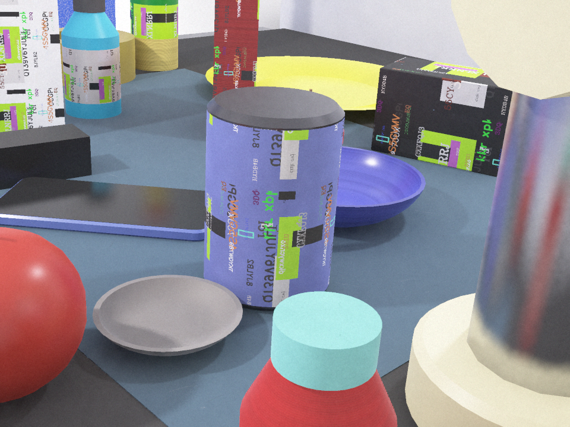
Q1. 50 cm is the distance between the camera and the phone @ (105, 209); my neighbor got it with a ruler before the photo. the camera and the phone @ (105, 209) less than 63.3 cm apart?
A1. Yes.

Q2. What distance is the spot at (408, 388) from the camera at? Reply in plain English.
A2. The spot at (408, 388) is at a depth of 33 cm.

